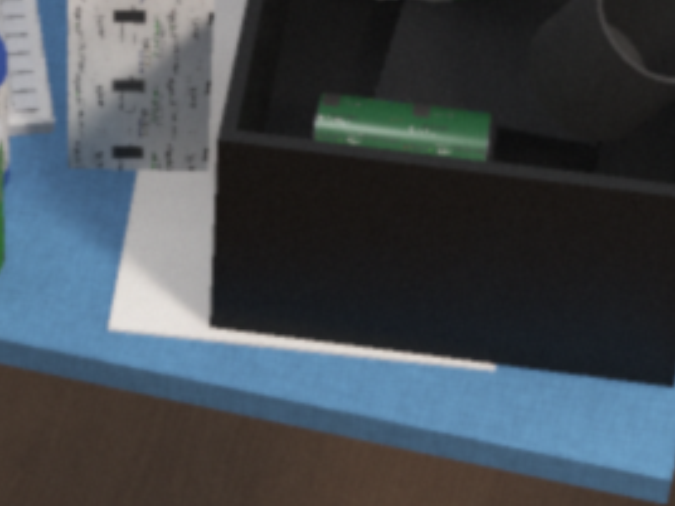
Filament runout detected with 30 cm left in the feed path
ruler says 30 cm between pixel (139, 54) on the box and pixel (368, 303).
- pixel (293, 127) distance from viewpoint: 317 cm.
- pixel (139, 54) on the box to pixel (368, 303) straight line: 30 cm.
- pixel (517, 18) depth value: 322 cm.
